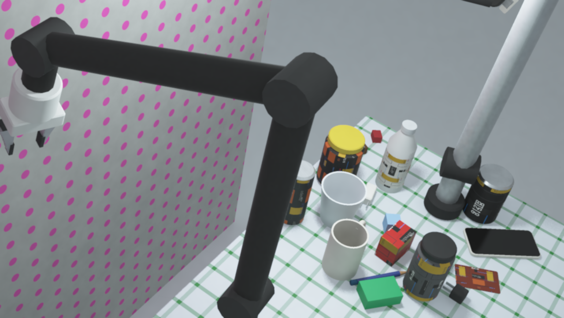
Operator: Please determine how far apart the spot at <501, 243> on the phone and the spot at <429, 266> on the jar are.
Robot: The vector from the spot at <501, 243> on the phone to the spot at <429, 266> on the jar has a length of 0.27 m.
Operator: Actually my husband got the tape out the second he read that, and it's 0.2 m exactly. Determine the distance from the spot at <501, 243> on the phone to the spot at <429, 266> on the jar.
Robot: As the crow flies, the spot at <501, 243> on the phone to the spot at <429, 266> on the jar is 0.2 m.
